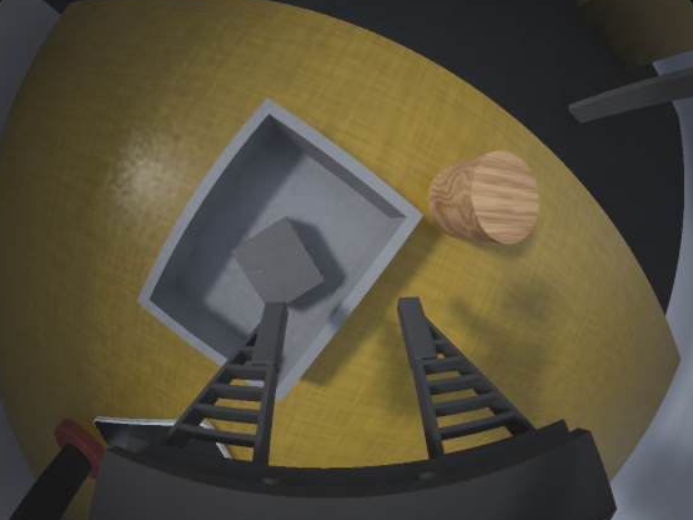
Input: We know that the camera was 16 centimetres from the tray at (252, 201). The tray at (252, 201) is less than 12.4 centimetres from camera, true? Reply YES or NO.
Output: NO.
